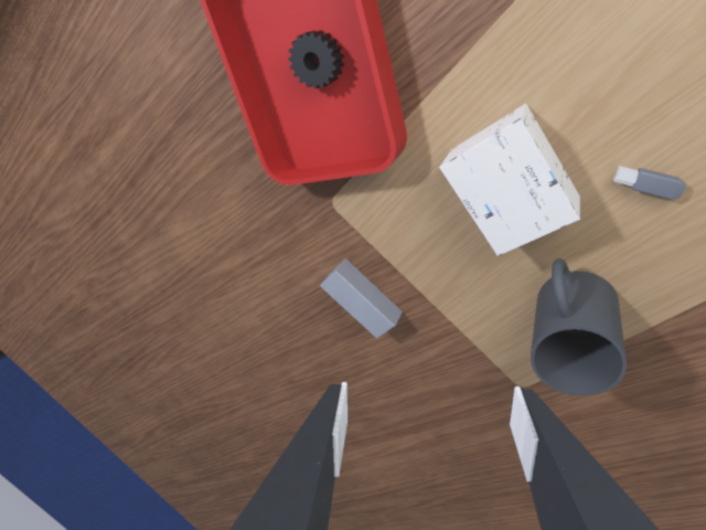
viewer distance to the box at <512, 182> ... 37.3 centimeters
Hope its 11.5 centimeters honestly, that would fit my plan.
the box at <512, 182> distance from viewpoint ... 37.3 centimeters
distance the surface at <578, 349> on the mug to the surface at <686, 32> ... 28 centimeters
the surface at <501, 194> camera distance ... 38.2 centimeters
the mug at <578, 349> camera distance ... 45.2 centimeters
